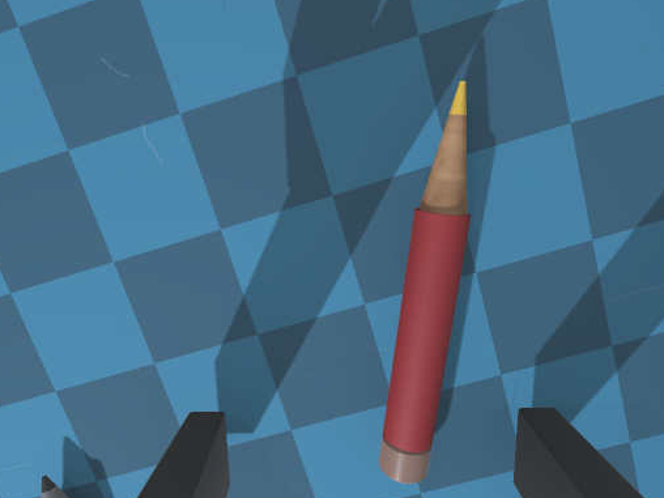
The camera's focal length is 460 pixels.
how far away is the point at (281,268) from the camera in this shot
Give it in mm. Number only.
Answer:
121
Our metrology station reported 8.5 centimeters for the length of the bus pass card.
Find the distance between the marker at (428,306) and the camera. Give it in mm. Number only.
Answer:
110
